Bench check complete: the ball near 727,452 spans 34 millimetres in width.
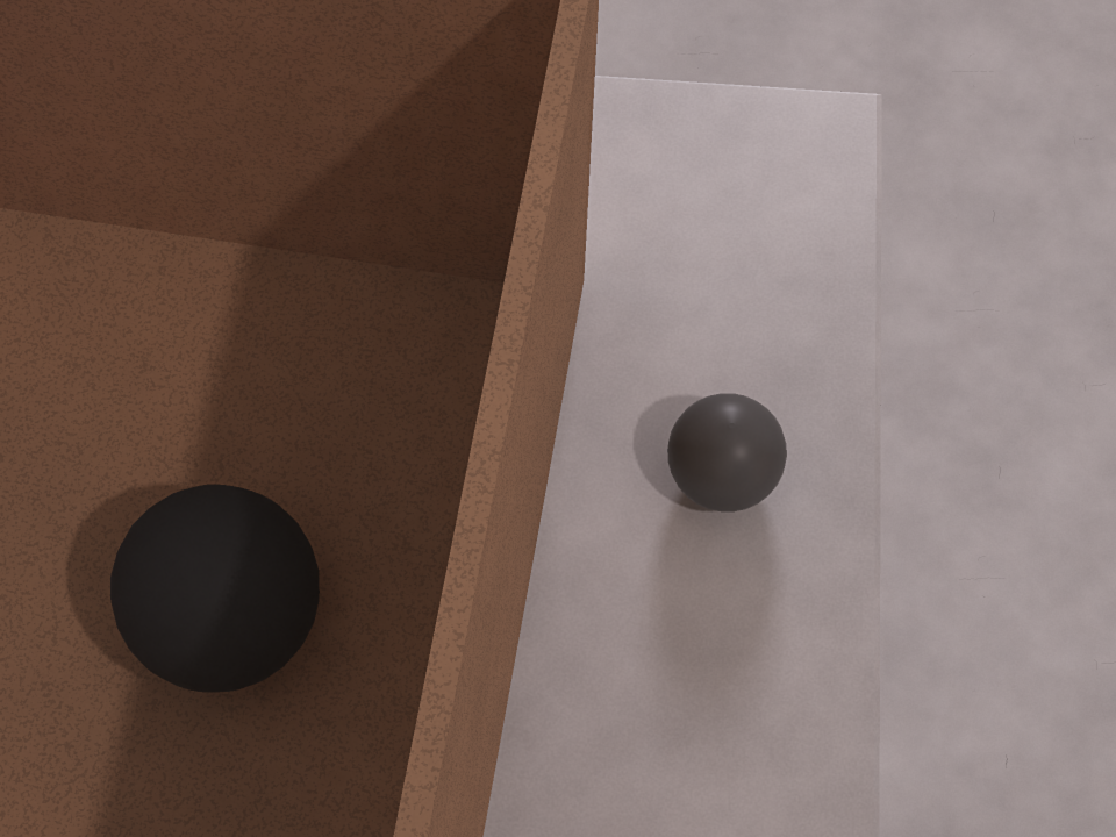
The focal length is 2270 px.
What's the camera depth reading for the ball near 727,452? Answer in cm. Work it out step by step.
True size ~ 3.4 cm (from the question)
Edge pixels: (667, 452), (786, 452)
Apparent size = 786 - 667 = 119 px
Distance from the camera = focal length * true size / apparent size = 2270 * 3.4 / 119 = 64.9 cm
